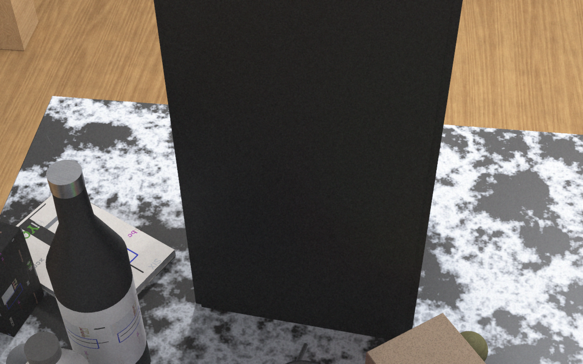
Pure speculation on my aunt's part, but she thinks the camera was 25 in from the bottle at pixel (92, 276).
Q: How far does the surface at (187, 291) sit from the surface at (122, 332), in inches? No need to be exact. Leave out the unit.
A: 7
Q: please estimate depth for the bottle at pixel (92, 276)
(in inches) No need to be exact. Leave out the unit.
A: 33
